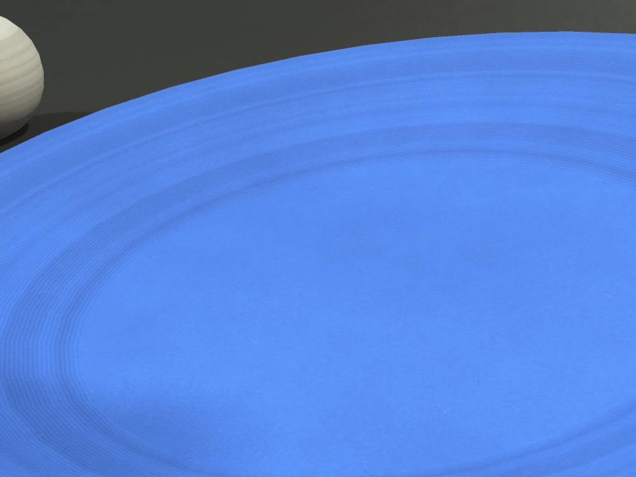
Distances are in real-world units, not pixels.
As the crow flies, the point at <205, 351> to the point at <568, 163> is 0.107m.
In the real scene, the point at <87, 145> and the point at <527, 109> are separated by 0.116m, point to point.
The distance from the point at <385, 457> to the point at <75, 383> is 0.067m.
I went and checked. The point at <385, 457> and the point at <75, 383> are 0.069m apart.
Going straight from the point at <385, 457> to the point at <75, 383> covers 0.069m.
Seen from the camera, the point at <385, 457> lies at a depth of 0.182m.
